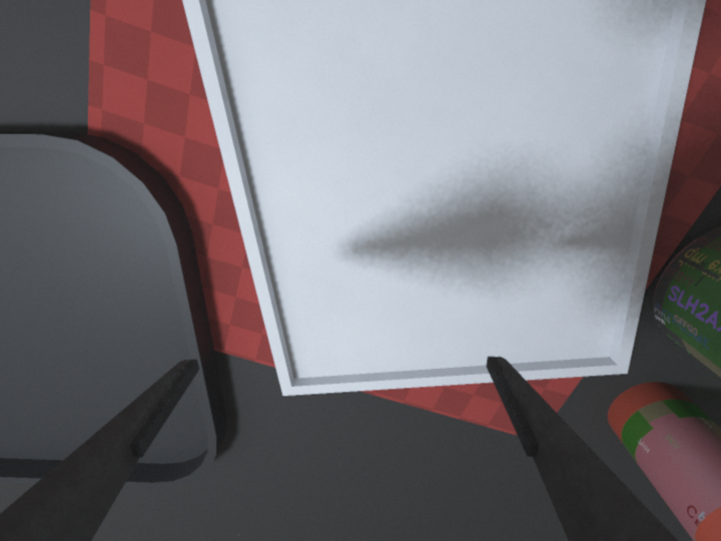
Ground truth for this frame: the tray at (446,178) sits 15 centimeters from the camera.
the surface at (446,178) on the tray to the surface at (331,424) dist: 15 centimeters
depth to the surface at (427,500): 23 centimeters
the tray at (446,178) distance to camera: 15 centimeters
